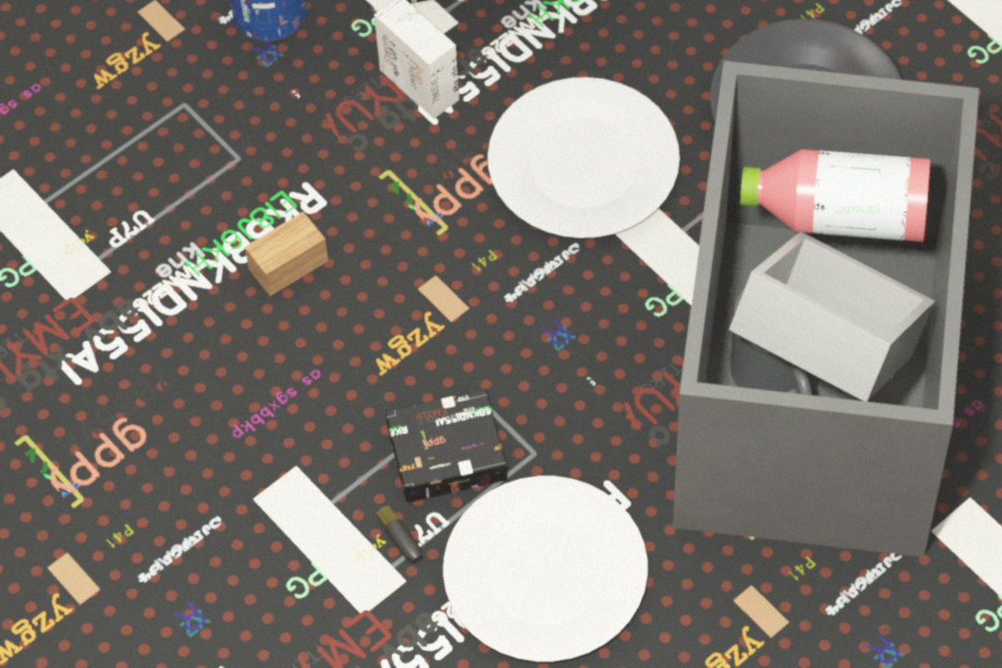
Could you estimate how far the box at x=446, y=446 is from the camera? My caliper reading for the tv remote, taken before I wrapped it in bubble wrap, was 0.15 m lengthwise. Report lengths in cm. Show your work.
Real size ~ 8.4 cm
Edges: (395, 457), (497, 434)
Size in pixels = sqrt((497 - 395)**2 + (457 - 434)**2) = 105 px
Focal length ~ 2970 px
Distance = focal length * real size / size in pixels = 2970 * 8.4 / 105 = 237.6 cm
